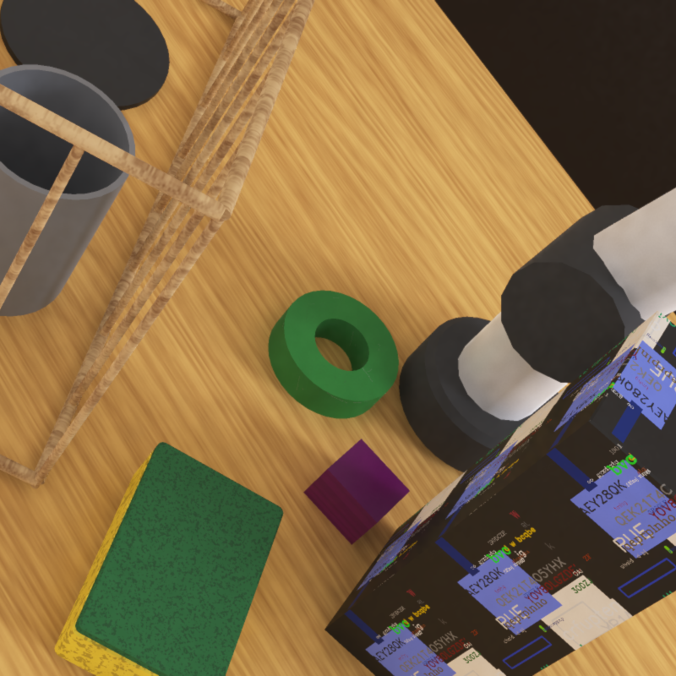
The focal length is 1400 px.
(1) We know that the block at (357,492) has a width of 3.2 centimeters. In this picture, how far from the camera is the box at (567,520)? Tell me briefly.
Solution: The camera is 44.3 centimeters from the box at (567,520).
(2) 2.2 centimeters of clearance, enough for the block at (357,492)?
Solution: no
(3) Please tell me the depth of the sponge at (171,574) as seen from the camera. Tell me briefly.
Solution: The camera is 49.8 centimeters from the sponge at (171,574).
